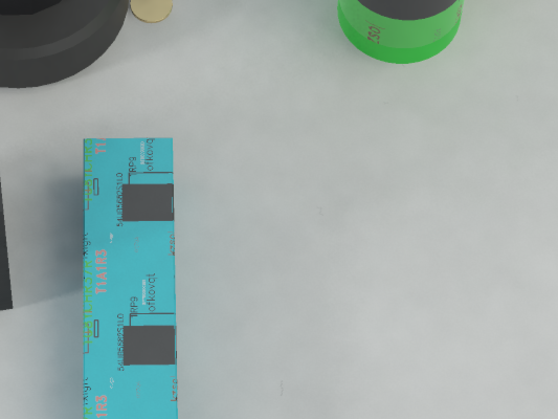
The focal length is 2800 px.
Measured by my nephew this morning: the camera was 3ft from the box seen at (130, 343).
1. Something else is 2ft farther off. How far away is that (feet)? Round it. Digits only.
5
